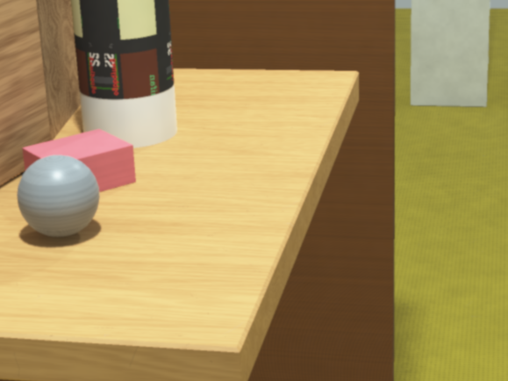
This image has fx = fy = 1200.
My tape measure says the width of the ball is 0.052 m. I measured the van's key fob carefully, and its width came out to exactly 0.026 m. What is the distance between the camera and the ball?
The camera is 0.759 m from the ball.

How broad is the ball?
0.052 m, as you mentioned.

